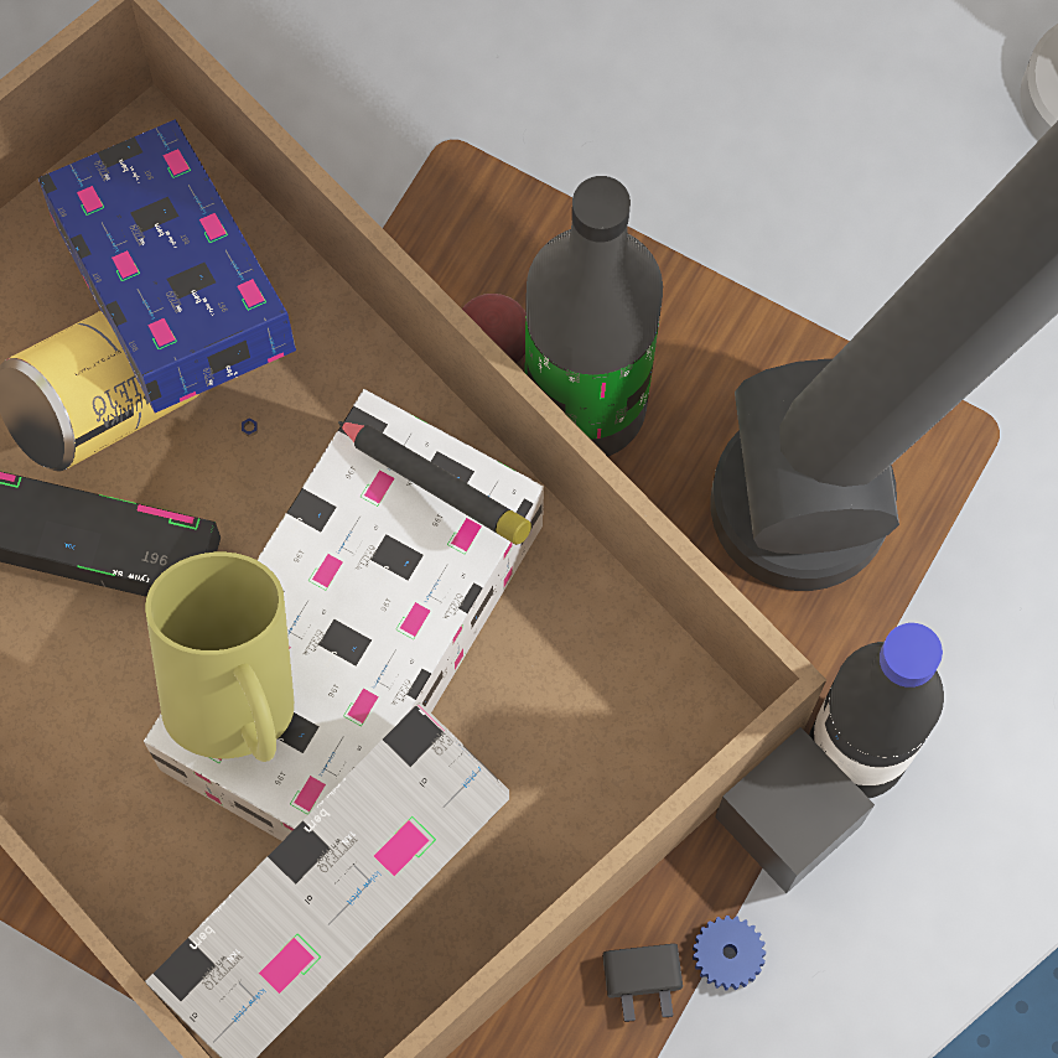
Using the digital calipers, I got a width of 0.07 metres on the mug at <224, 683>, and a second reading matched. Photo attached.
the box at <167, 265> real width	0.09 metres
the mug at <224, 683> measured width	0.07 metres
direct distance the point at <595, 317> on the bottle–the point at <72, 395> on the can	0.31 metres
